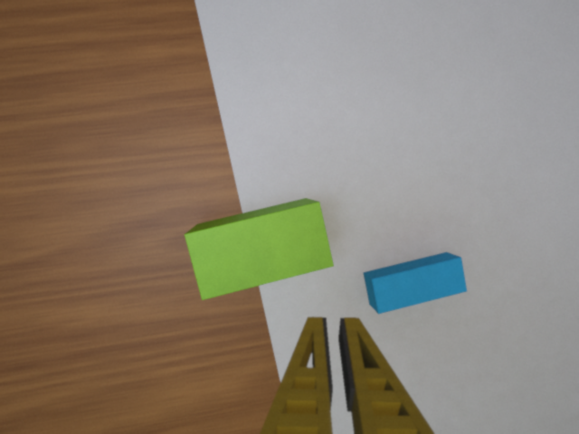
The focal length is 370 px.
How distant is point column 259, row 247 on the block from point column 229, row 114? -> approximately 10.8 cm
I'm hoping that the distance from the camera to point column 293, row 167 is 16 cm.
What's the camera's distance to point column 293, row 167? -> approximately 28.5 cm
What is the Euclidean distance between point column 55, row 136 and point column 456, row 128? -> approximately 30 cm
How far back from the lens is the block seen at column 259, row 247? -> approximately 23 cm
